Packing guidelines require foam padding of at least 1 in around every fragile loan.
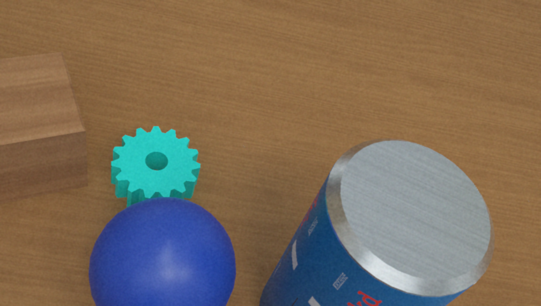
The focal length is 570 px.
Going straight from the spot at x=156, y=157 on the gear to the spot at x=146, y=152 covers 0.3 in.
